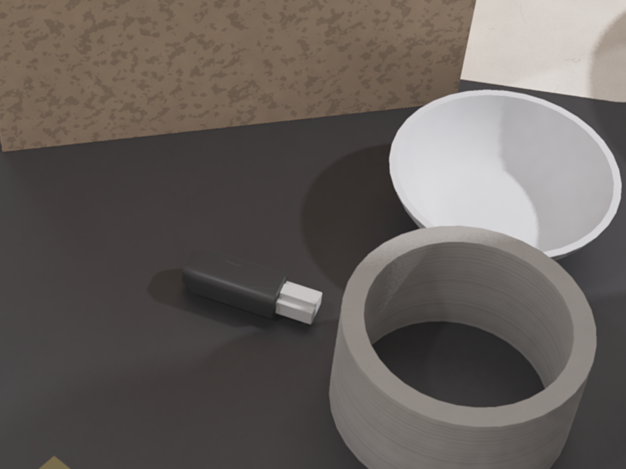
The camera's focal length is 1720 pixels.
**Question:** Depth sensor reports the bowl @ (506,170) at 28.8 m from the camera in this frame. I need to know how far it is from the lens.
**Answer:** I think there's been a mix-up: it looks like 28.8 in, not 28.8 m.

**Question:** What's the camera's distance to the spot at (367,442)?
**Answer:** 24.5 in.

